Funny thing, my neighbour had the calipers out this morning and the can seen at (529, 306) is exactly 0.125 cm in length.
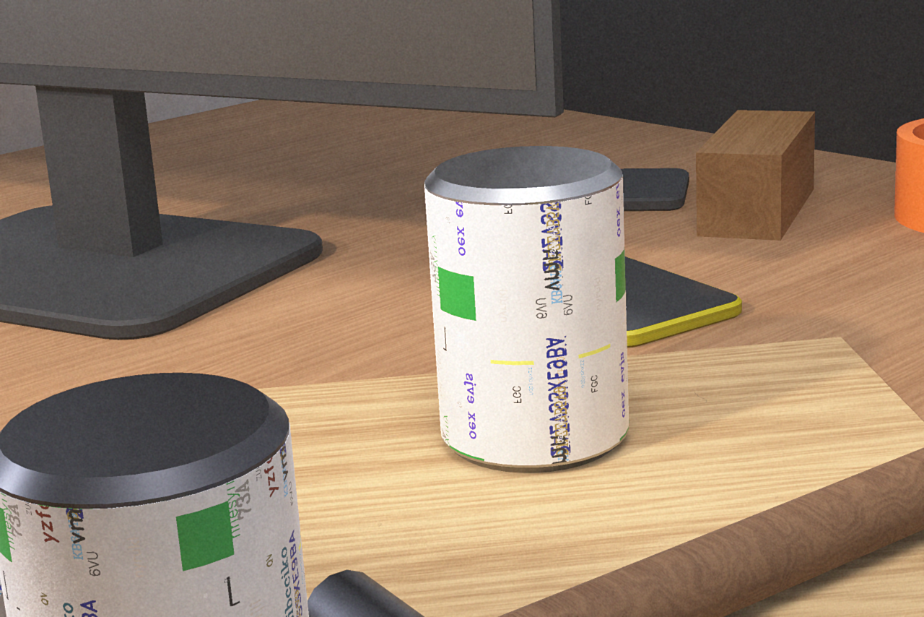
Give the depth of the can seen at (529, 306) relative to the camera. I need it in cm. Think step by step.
0.125 cm can't be right, so I'll go by the picture.
True span ≈ 12.5 cm
Endpoints: (522, 147), (531, 472)
Apparent span = √((531 − 522)² + (472 − 147)²) = 325 px
Focal length ≈ 1600 px
Depth = focal length × true span ÷ apparent span = 1600 × 12.5 ÷ 325 = 61.5 cm
